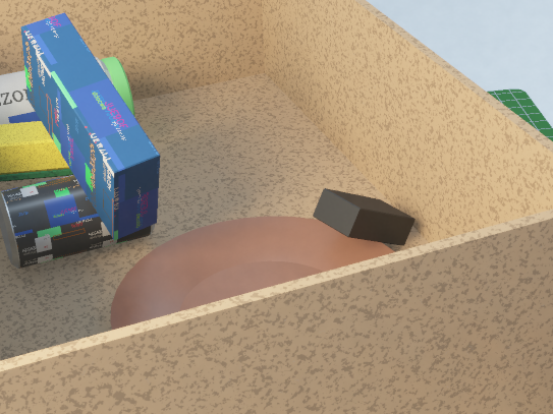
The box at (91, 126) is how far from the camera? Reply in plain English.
The box at (91, 126) sits about 85.2 cm away.

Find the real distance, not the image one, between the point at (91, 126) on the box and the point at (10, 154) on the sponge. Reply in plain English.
I get 14 cm.

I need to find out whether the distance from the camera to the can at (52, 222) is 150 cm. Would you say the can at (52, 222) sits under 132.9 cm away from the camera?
Yes.

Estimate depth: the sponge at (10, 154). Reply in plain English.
96.1 cm.

